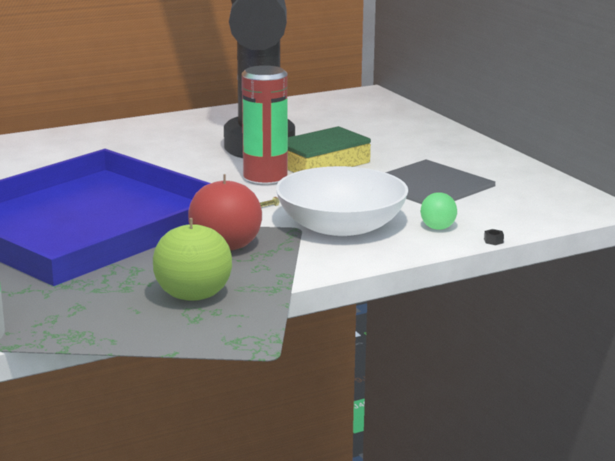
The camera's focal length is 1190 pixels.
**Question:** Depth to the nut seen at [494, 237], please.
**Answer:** Around 124.4 cm.

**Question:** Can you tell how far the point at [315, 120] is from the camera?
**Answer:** About 165.6 cm.

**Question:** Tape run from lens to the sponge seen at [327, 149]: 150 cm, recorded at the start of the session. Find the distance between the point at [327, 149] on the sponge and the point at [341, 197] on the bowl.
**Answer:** 12.5 cm

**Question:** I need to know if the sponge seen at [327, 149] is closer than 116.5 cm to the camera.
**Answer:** No.

